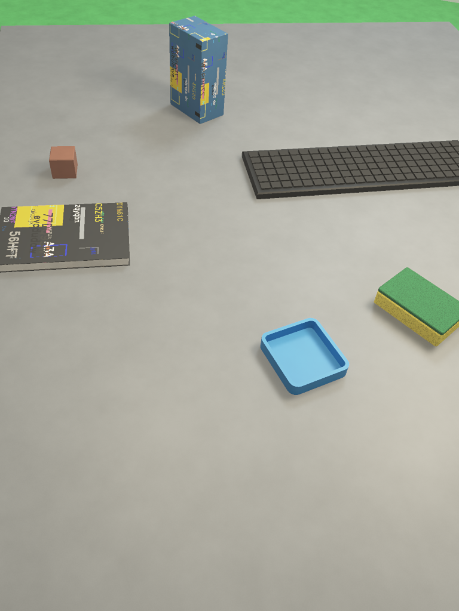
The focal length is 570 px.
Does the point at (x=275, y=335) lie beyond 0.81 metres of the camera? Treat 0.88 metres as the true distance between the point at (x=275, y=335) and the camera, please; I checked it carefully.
yes
